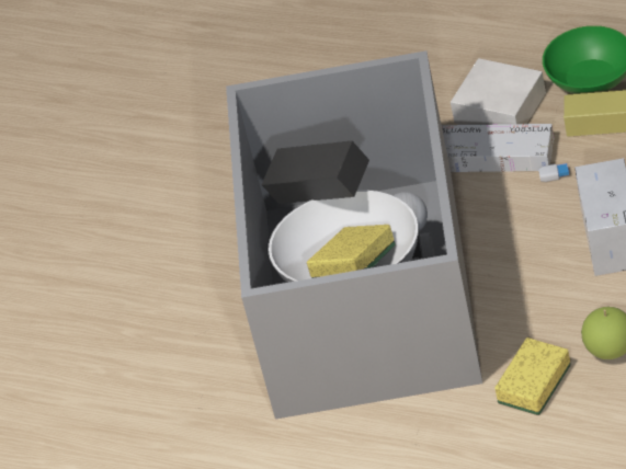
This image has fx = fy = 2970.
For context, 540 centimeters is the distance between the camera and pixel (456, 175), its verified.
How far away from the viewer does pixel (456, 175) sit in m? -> 5.4 m
